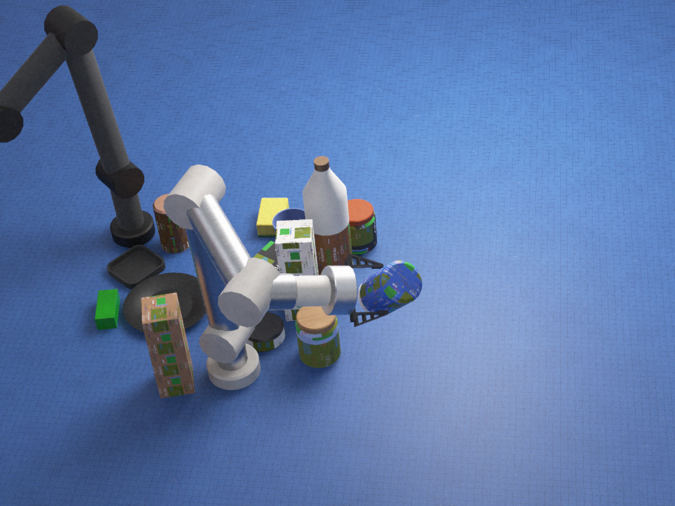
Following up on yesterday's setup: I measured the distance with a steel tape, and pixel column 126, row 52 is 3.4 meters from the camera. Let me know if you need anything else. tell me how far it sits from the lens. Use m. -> 3.4
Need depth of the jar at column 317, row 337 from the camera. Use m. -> 2.4
